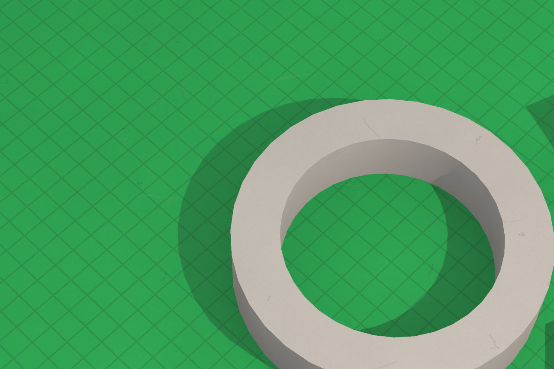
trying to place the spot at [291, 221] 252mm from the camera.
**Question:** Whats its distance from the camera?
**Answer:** 509mm

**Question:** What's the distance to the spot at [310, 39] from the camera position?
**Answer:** 550mm

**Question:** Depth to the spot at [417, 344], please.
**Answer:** 460mm

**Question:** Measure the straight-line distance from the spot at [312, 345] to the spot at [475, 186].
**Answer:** 86mm

